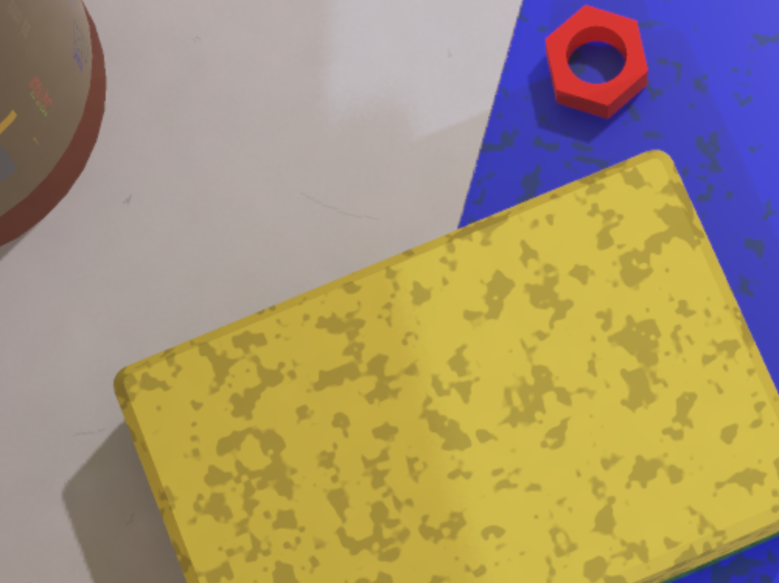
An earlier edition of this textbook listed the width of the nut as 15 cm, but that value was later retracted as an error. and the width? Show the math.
Depth: about 47.4 cm
Edge pixels: (551, 71), (642, 51)
Span in pixels = sqrt((642 - 551)^2 + (71 - 51)^2) = 93 px
Focal length: about 2770 px
Real span = depth * span in pixels / focal length = 47.4 * 93 / 2770 = 1.6 cm
